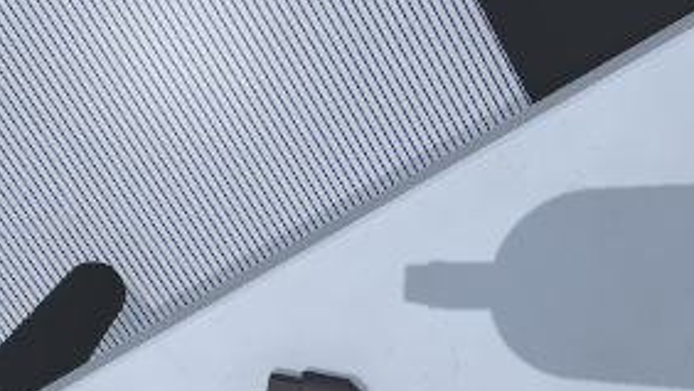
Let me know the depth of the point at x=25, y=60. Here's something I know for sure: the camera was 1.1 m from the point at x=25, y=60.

The stated value is 1.1 m.

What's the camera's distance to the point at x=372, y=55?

It's 1.121 m away.

